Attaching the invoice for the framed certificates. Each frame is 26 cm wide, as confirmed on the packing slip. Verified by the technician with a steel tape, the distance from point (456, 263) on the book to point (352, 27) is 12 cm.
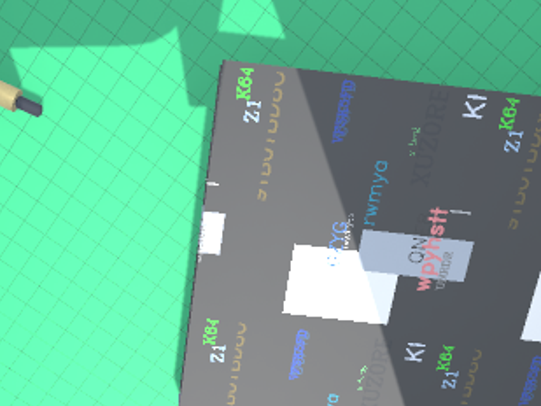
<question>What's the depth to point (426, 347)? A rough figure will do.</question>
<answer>around 27 cm</answer>
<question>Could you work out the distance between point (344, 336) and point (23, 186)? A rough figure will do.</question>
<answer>around 18 cm</answer>
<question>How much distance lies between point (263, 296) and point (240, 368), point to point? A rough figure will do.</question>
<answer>around 4 cm</answer>
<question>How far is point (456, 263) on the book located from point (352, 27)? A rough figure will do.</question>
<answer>12 cm</answer>
